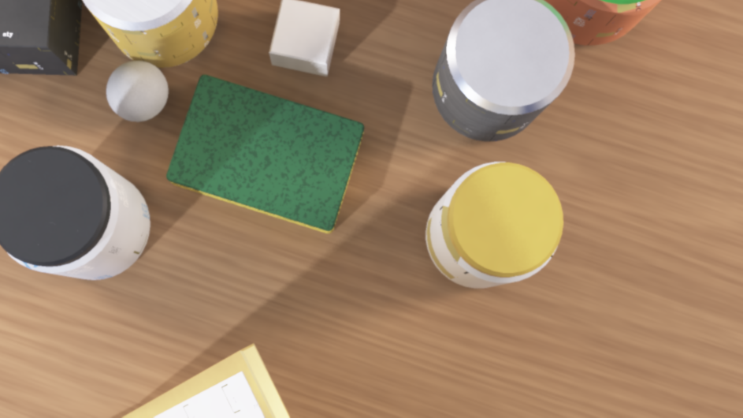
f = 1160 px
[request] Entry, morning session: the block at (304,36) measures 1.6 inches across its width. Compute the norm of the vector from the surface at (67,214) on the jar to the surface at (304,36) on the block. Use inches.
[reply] around 8.2 inches
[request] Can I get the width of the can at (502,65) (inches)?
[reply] around 2.9 inches
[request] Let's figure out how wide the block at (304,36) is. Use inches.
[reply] 1.6 inches
